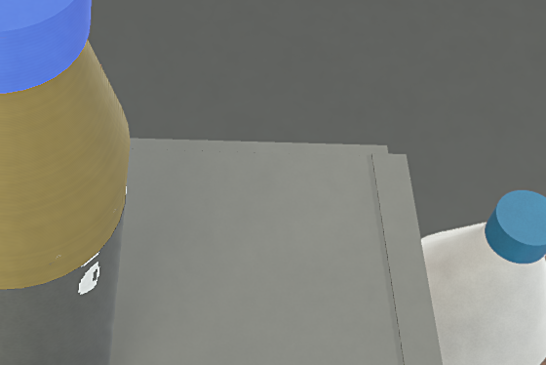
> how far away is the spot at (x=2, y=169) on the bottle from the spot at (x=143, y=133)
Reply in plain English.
A string stretched from the spot at (x=2, y=169) on the bottle to the spot at (x=143, y=133) would measure 59.3 in.
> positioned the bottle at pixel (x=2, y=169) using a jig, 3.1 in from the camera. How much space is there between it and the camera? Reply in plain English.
Seen from the camera, the bottle at pixel (x=2, y=169) lies at a depth of 3.1 in.
